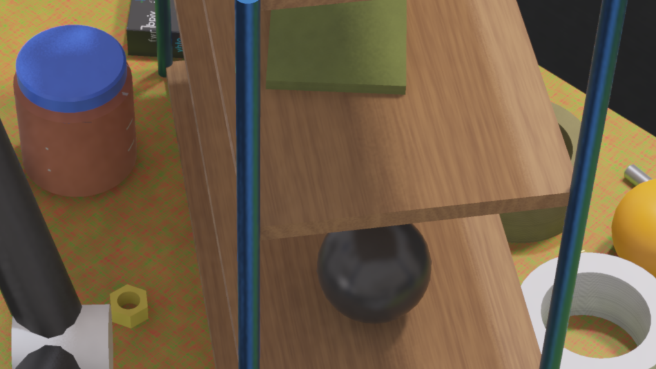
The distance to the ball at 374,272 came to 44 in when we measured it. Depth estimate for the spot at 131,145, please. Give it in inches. roughly 56.7 in
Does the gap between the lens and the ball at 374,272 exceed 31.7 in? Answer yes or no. yes
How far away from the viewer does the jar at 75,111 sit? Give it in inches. roughly 54.2 in
